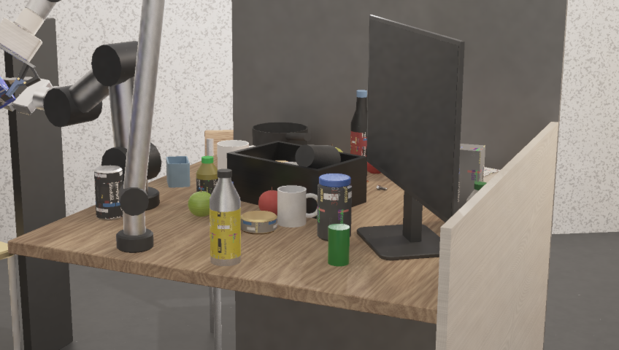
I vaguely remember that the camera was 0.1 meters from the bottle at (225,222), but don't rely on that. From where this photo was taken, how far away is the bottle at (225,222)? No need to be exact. 2 meters
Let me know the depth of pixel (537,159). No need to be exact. 2.5 meters
